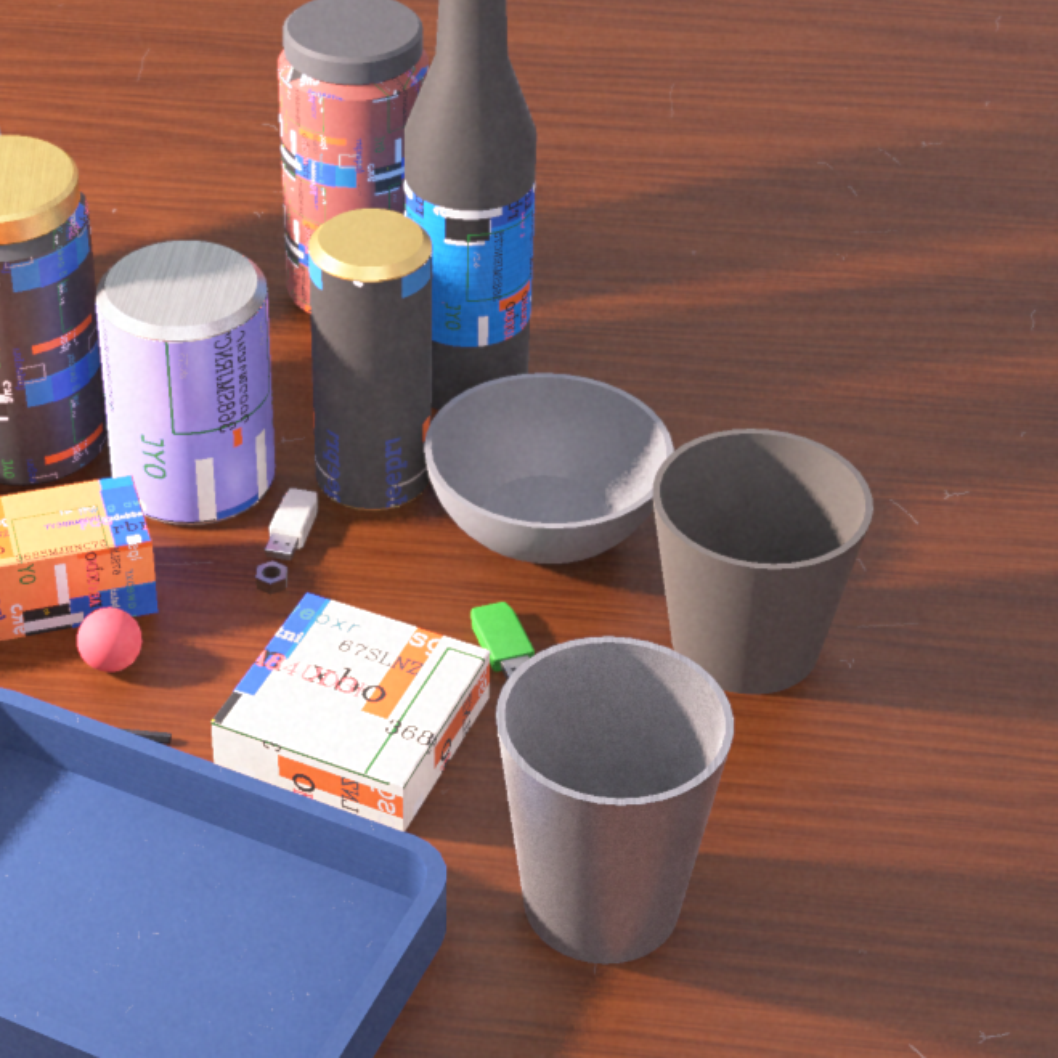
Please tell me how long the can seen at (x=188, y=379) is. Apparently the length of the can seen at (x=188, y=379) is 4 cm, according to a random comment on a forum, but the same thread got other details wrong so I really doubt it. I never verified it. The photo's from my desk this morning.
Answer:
around 12.6 cm
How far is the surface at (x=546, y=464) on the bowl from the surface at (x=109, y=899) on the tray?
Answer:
around 31.1 cm
